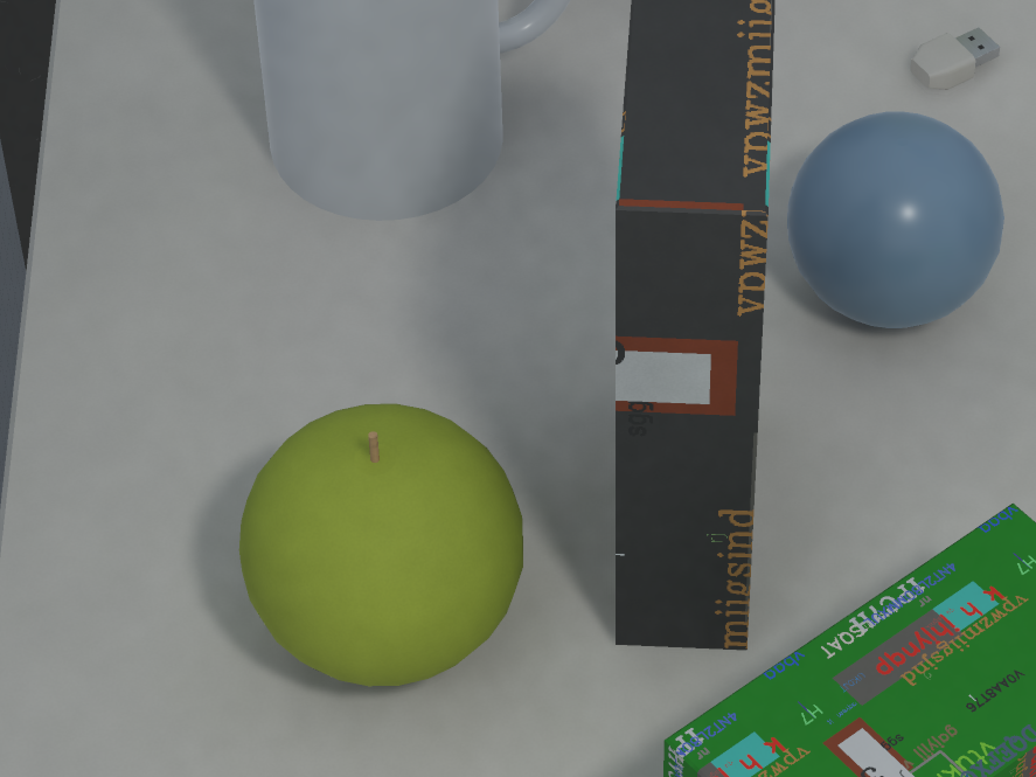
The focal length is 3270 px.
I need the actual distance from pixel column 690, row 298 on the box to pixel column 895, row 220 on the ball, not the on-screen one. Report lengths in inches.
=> My estimate is 6.3 in.
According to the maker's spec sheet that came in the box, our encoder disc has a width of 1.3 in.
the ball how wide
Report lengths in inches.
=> That'd be about 2.6 in.
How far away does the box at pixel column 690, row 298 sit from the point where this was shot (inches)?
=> The box at pixel column 690, row 298 sits about 32.7 in away.
